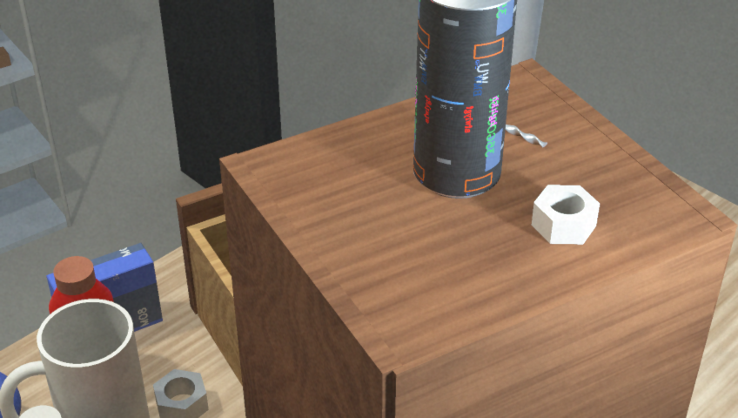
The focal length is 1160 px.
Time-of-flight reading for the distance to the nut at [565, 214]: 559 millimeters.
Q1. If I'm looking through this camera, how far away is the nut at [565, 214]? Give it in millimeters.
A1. 559 millimeters

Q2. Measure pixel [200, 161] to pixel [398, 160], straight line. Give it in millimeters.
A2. 1656 millimeters

